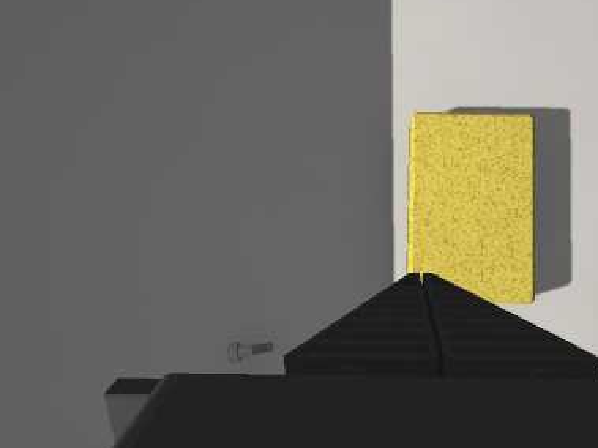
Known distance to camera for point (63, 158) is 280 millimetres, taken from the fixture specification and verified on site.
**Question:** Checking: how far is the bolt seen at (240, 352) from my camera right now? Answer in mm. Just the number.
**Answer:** 248

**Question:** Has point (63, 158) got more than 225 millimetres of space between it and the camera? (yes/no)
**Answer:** yes

